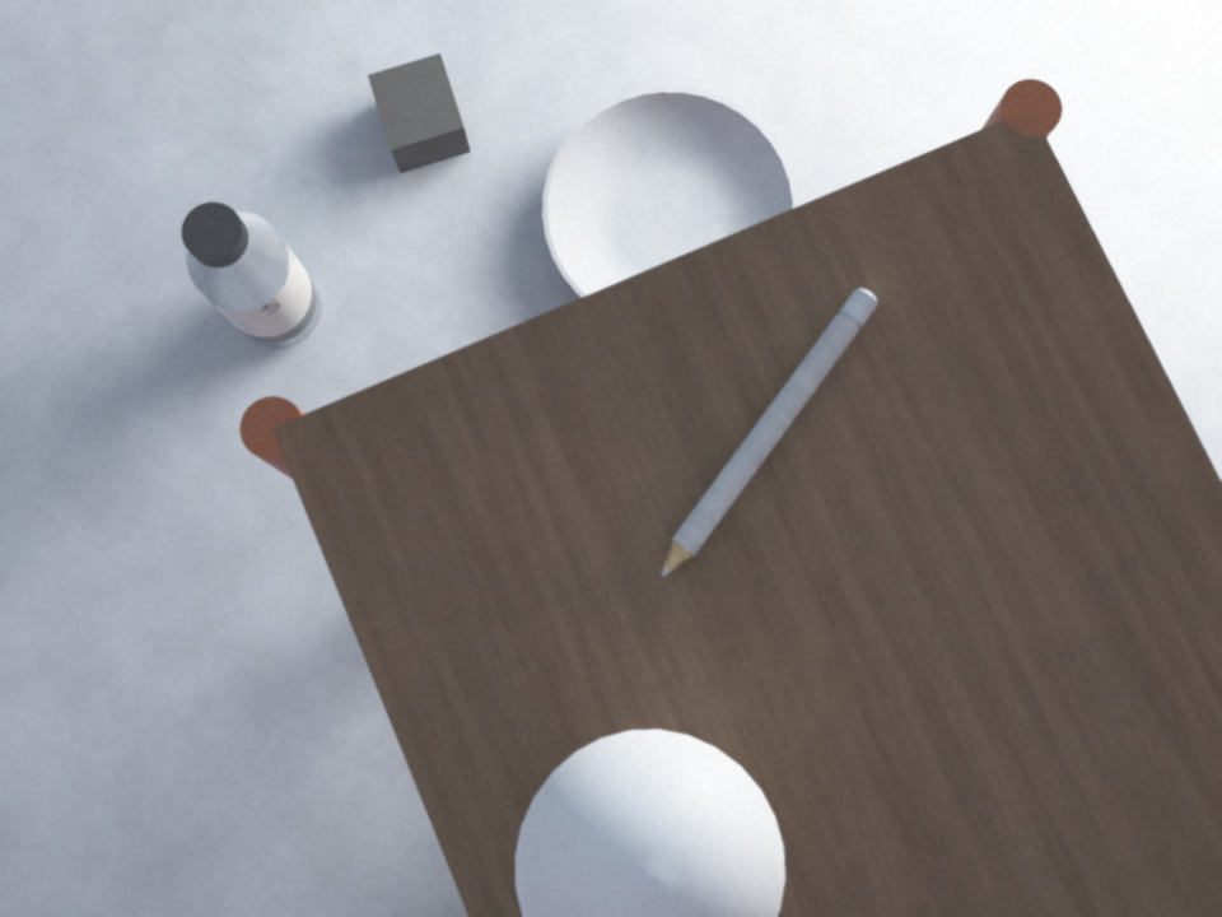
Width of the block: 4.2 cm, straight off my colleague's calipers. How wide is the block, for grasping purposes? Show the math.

Real size = 4.2 cm (given)
There's nothing to calculate: the width is 4.2 cm.
